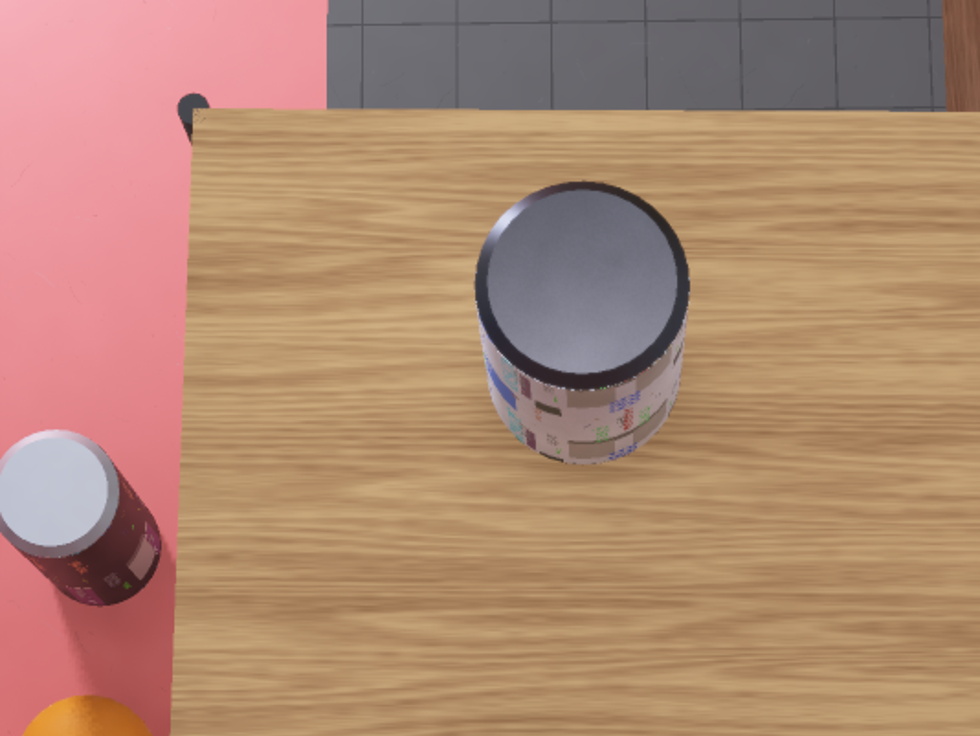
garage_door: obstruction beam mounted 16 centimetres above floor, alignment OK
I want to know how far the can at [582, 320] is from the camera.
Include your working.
True size ≈ 6.3 cm
Opposite edges: (479, 323), (685, 323)
Size in the image = 685 - 479 = 206 px
Focal length ≈ 3120 px
Depth = focal length · true size / size in the image = 3120 · 6.3 / 206 = 95.4 cm
